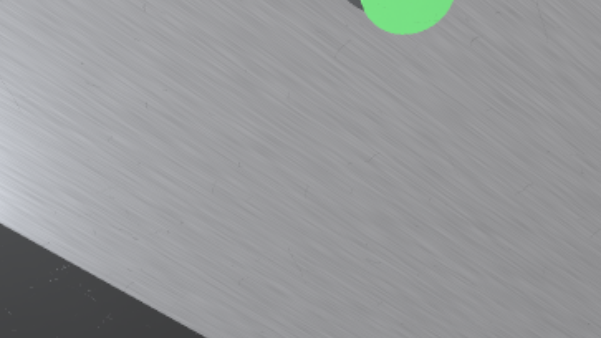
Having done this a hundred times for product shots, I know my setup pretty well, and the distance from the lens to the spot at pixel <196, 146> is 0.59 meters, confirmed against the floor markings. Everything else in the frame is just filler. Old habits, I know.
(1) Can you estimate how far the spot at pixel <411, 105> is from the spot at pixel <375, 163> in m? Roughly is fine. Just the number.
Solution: 0.05
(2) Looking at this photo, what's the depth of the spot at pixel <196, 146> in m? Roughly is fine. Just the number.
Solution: 0.59
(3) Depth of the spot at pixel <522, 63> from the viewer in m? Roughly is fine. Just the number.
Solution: 0.58
